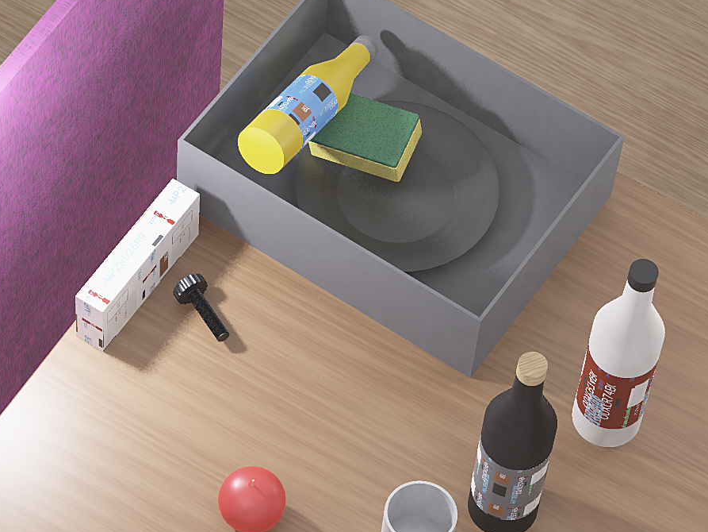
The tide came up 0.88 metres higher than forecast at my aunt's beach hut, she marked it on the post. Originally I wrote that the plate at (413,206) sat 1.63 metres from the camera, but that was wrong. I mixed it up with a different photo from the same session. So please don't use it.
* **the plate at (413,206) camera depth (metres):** 3.62
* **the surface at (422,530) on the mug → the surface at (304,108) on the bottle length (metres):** 0.49
